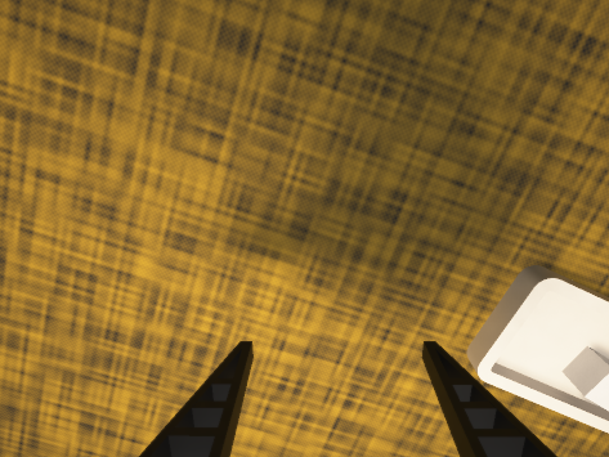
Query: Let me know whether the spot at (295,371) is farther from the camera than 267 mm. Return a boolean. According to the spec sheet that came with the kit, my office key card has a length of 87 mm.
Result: False.
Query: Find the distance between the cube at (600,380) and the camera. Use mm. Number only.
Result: 196
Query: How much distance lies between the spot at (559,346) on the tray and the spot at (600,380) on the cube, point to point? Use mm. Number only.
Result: 23
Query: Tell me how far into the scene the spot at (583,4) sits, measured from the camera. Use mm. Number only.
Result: 166
